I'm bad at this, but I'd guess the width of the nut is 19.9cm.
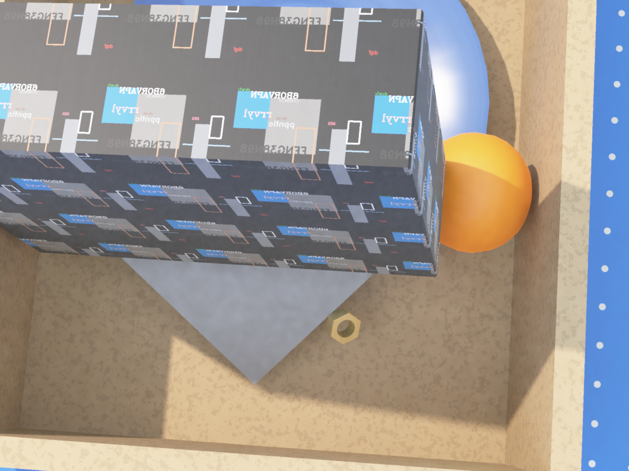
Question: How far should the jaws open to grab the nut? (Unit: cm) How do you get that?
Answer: Distance ≈ 58.8 cm
Opposite edges: (328, 315), (357, 336)
Size in pixels = √((357 − 328)² + (336 − 315)²) = 36 px
Focal length ≈ 1080 px
Real size = distance × size in pixels ÷ focal length = 58.8 × 36 ÷ 1080 = 2.0 cm
